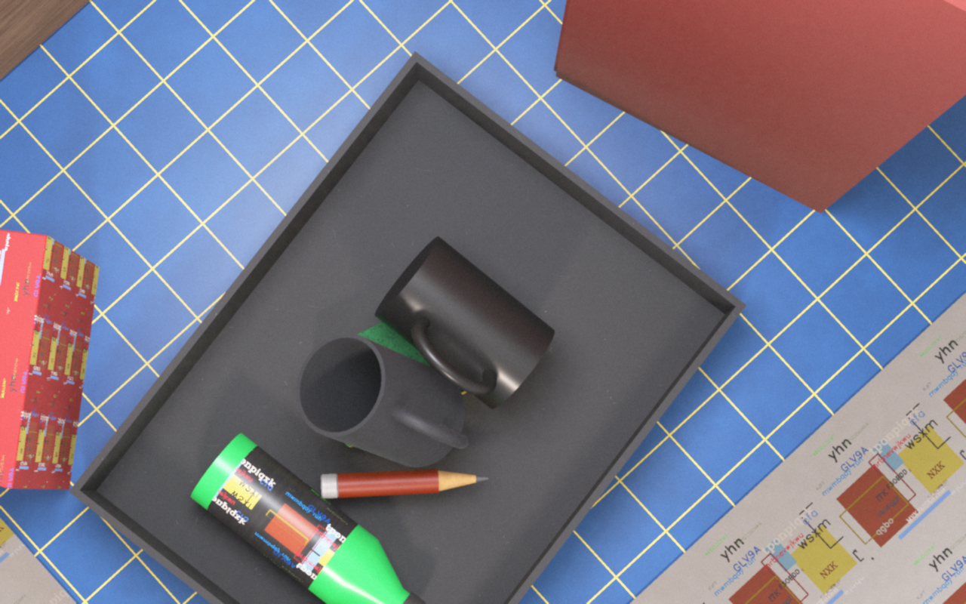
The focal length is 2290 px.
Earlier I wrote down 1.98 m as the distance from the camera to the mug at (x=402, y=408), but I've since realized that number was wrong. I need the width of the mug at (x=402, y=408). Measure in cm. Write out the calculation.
Depth: about 157.4 cm
Edge pixels: (367, 451), (403, 354)
Span in the image = sqrt((403 - 367)^2 + (451 - 354)^2) = 103 px
Physical span = depth * span in the image / focal length = 157.4 * 103 / 2290 = 7.1 cm
